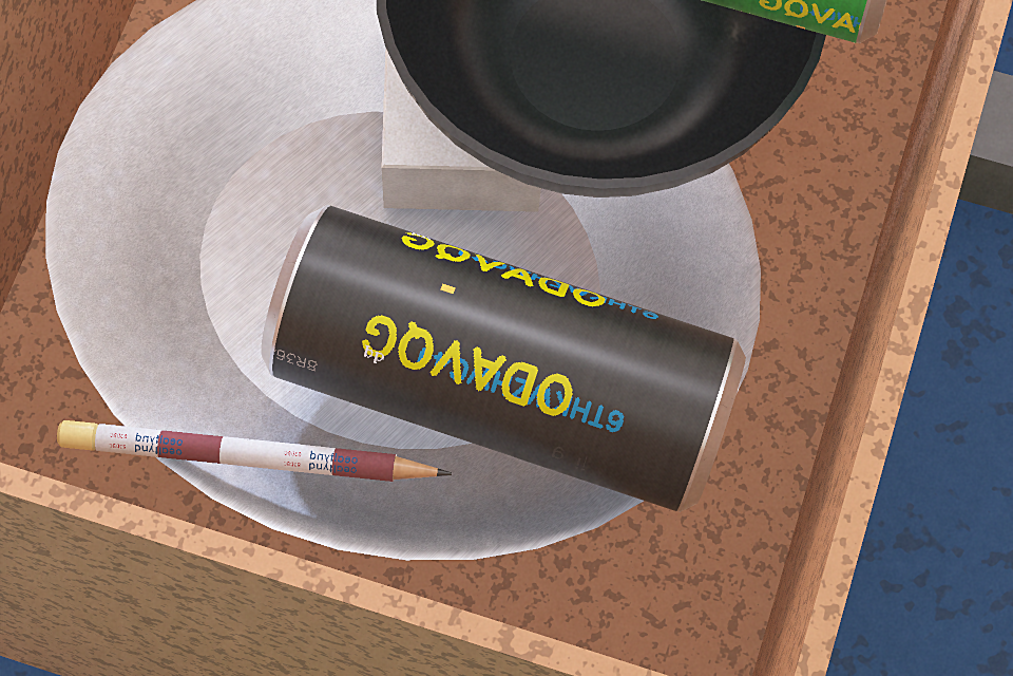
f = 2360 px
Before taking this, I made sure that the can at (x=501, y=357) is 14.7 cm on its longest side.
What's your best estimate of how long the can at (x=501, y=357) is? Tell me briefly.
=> 14.7 cm end to end.
